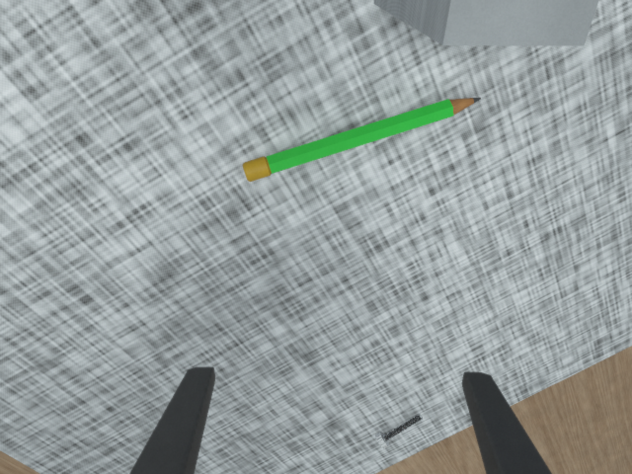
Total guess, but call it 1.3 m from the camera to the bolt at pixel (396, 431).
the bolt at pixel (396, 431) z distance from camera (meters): 0.403
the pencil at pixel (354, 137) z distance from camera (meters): 0.256
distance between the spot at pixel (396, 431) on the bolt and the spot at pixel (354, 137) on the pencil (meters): 0.251
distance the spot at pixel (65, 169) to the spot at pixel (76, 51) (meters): 0.055
